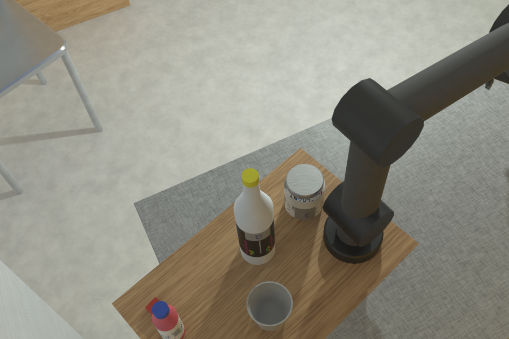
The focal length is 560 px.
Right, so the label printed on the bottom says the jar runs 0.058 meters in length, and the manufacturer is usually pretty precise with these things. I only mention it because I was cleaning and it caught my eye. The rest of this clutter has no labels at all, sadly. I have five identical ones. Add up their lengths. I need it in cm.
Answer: 29
